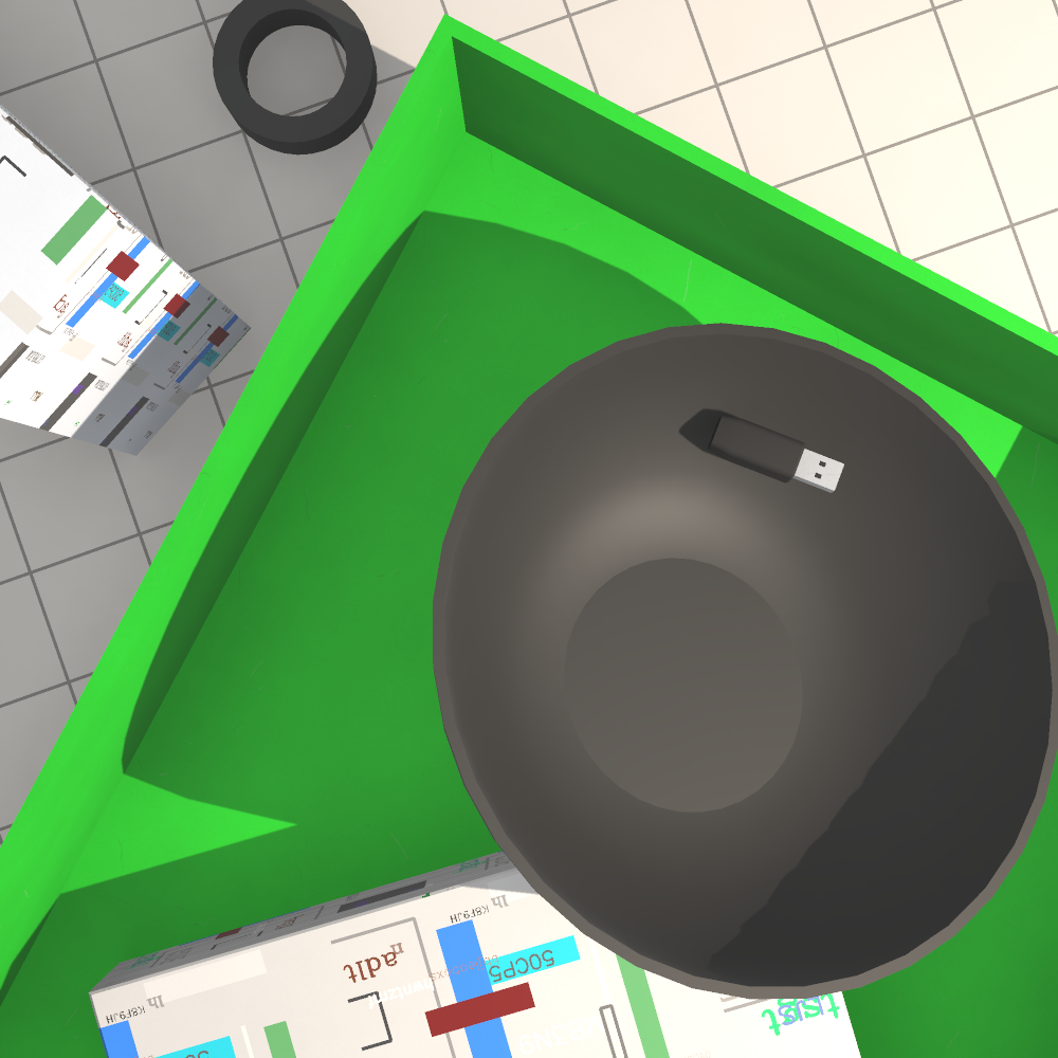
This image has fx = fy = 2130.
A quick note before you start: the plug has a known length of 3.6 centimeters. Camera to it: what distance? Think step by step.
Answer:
Real size = 3.6 cm (your figure)
Edges: (714, 431), (838, 479)
Apparent size = √((838 − 714)² + (479 − 431)²) = 133 px
Depth = focal length × real size / apparent size = 2130 × 3.6 / 133 = 57.7 cm
